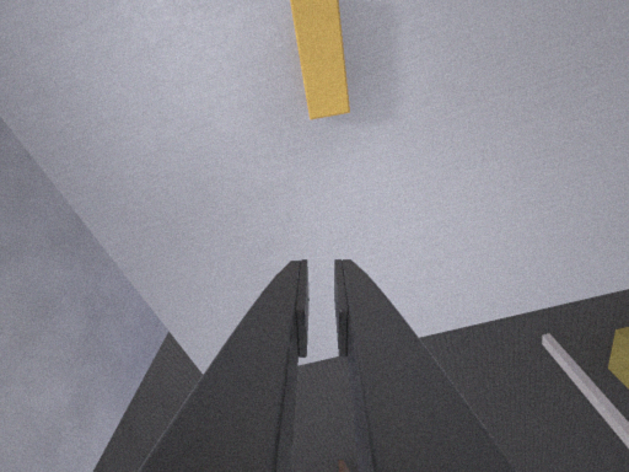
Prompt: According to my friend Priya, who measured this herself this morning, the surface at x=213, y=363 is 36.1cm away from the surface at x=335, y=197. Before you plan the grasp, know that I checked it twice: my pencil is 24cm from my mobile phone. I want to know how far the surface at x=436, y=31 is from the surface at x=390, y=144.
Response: ~12.6cm

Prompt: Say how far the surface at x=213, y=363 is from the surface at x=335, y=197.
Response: 36.1cm

